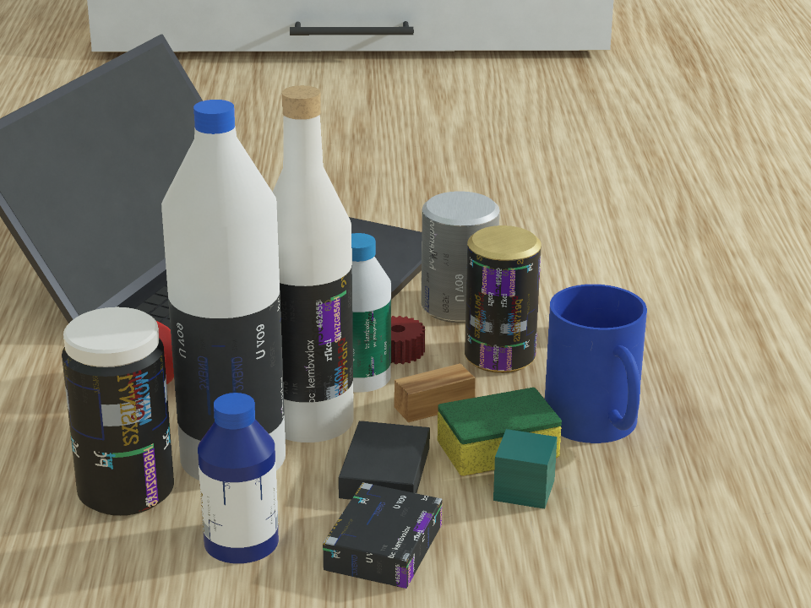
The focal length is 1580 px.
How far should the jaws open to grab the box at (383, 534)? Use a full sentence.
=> Measured across, the box at (383, 534) comes to 7.3 cm.
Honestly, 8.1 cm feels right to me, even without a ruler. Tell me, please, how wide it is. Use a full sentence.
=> For the box at (383, 534), the width is 7.3 cm.
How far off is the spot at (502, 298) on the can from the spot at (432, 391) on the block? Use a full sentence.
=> The straight-line distance between the spot at (432, 391) on the block and the spot at (502, 298) on the can is 10.9 cm.
